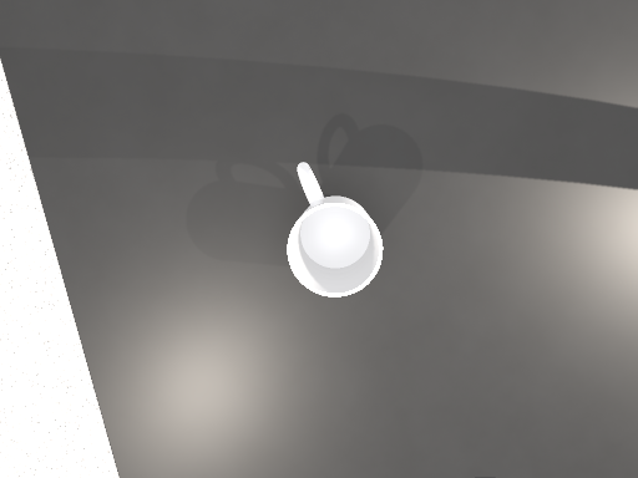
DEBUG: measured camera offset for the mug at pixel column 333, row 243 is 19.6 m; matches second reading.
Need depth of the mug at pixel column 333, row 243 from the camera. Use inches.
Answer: I think there's been a mix-up: it looks like 19.6 inches, not 19.6 m.
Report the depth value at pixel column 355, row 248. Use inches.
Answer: 19.6 inches
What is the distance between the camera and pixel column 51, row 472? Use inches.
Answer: 49.3 inches
